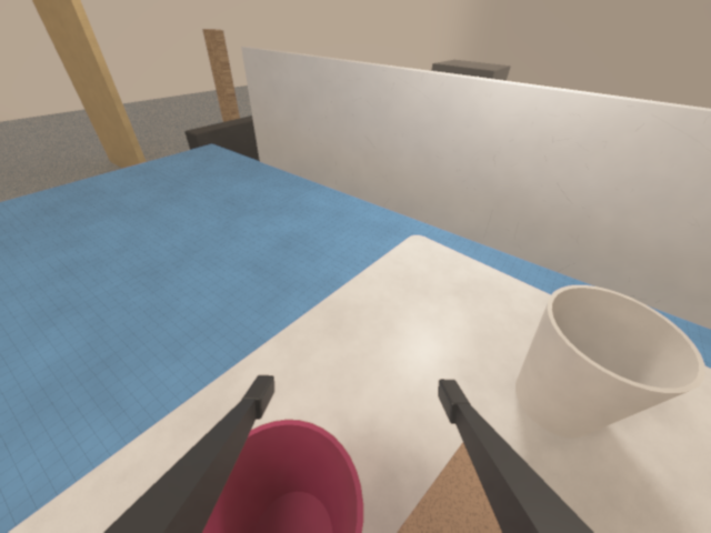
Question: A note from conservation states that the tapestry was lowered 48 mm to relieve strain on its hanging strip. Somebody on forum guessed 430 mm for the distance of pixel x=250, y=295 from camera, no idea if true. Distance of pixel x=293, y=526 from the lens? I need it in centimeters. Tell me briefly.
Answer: I'd say 19.6 centimeters.

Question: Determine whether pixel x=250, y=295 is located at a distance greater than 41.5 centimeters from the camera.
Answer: No

